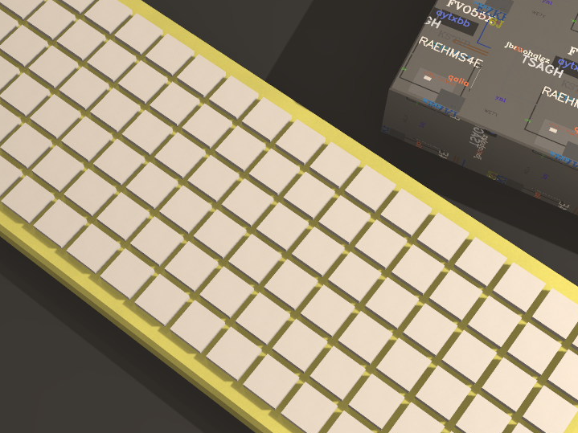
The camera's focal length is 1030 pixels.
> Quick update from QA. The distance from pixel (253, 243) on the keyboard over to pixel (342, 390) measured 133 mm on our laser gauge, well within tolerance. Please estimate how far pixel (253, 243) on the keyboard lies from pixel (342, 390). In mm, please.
133 mm
